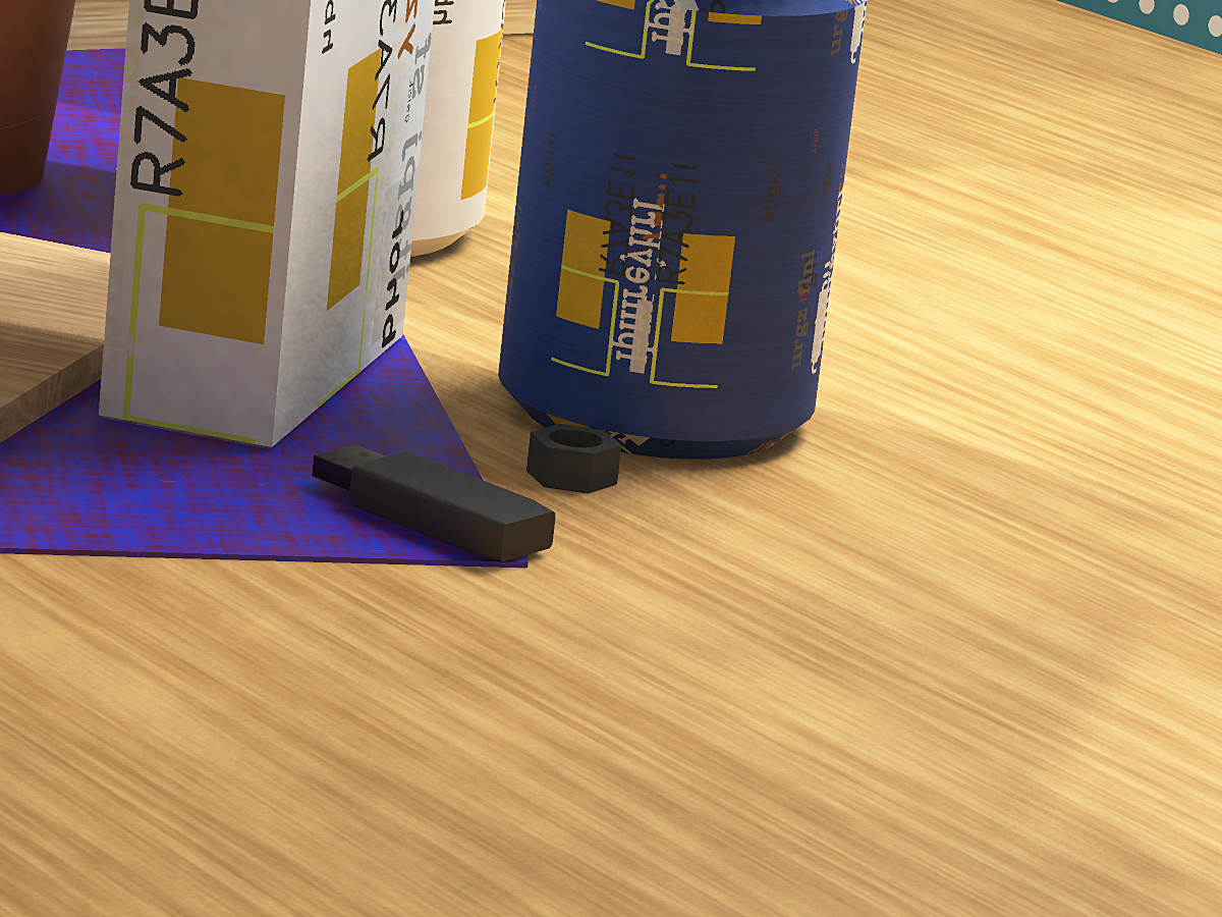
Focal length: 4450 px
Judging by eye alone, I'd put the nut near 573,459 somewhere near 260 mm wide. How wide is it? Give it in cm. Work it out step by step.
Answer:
Distance ≈ 88.7 cm
Edge pixels: (528, 452), (618, 465)
Apparent size = √((618 − 528)² + (465 − 452)²) = 91 px
Actual size = distance × apparent size / focal length = 88.7 × 91 / 4450 = 1.8 cm
